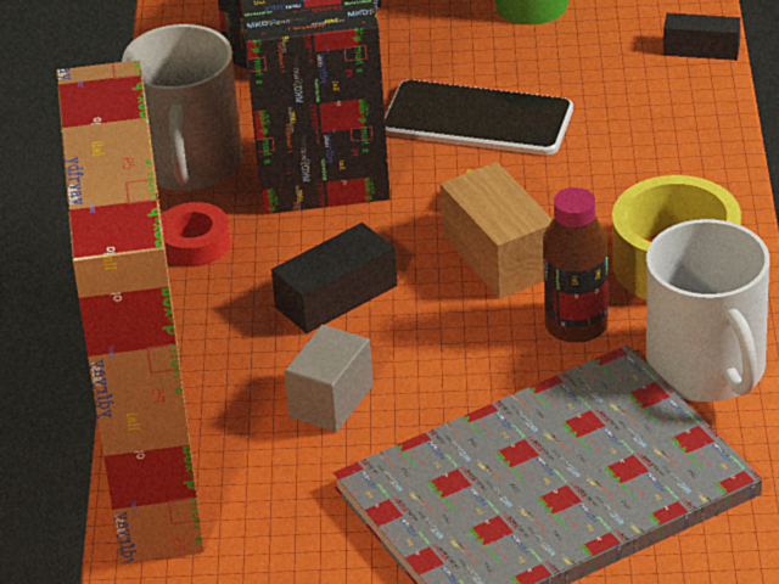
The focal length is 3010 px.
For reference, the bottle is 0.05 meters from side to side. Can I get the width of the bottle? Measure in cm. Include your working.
Physical size = 5.0 cm (as stated)
So the width is 5.0 cm.
